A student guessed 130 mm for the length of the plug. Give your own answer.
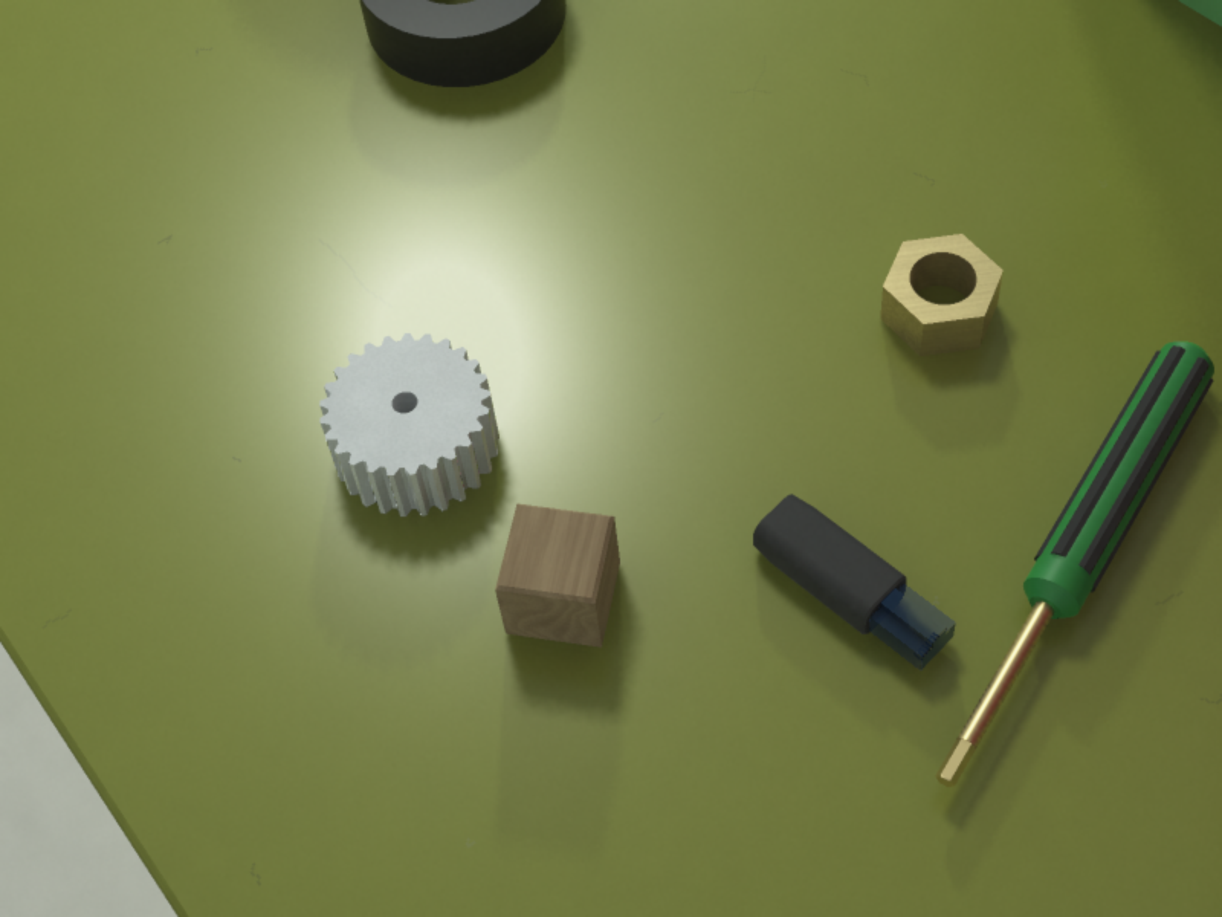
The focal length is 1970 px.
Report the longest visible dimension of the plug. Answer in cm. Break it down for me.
Depth ≈ 44.0 cm
Edge pixels: (767, 514), (939, 648)
Apparent span = √((939 − 767)² + (648 − 514)²) = 218 px
Actual span = depth × apparent span / focal length = 44.0 × 218 / 1970 = 4.9 cm
